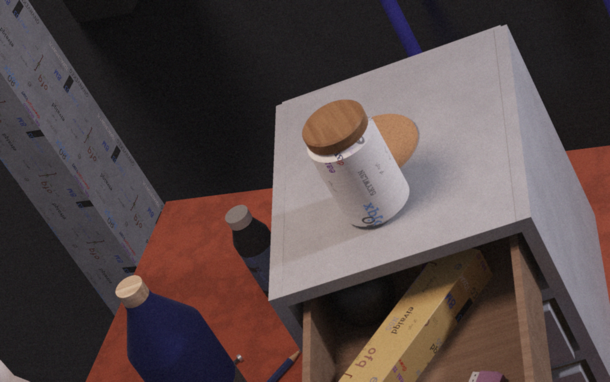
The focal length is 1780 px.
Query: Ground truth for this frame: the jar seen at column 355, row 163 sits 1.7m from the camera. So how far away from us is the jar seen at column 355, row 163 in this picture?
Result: 1.7m
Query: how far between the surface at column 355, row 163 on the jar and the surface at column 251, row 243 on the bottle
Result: about 0.5m
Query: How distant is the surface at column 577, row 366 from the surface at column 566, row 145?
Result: about 1.5m
